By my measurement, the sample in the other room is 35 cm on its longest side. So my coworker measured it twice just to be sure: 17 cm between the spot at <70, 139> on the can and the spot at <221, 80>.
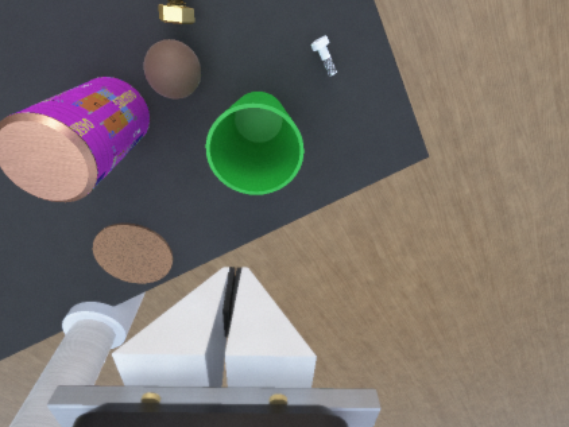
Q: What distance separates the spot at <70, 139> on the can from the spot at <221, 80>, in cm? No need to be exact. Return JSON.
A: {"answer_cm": 17}
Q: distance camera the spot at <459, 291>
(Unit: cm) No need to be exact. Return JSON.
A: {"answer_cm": 182}
